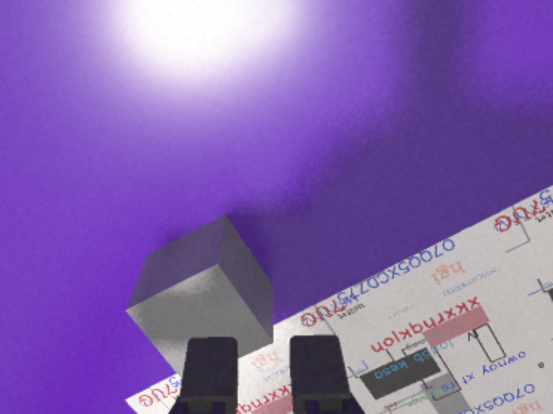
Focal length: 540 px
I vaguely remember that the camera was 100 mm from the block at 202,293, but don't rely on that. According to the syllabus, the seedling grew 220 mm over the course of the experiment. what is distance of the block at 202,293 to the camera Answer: 128 mm from the camera.
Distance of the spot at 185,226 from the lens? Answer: 150 mm or so.
